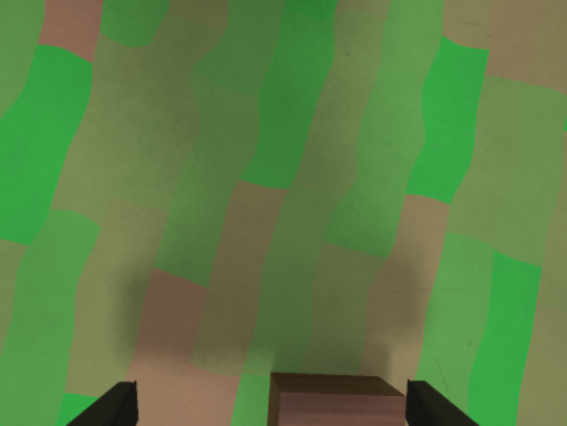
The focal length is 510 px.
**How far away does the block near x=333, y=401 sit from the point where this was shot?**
16.9 cm

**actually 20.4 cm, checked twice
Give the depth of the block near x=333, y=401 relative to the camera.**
20.4 cm

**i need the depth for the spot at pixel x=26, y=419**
22 cm

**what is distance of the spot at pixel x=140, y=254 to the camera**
23.2 cm

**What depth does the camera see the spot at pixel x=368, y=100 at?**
25.3 cm

